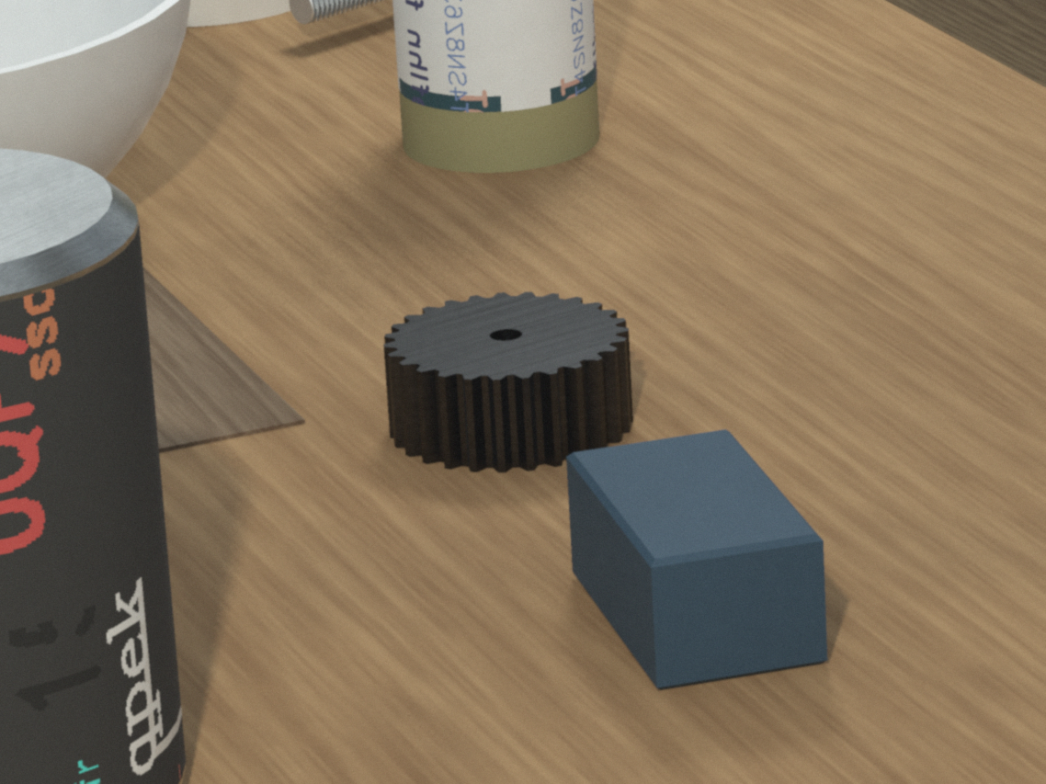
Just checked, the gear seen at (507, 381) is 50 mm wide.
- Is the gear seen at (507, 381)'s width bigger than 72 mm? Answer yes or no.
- no
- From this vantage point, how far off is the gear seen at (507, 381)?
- approx. 1016 mm
